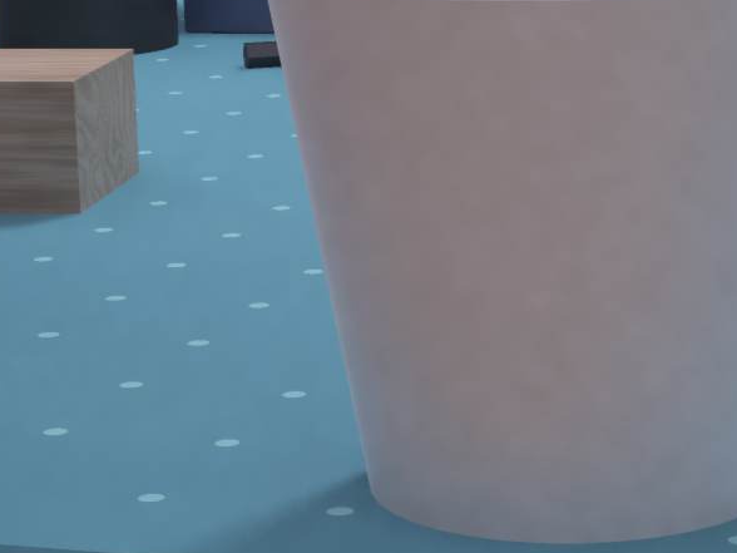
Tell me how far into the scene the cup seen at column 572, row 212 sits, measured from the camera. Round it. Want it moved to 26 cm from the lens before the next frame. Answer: Approx. 39 cm.
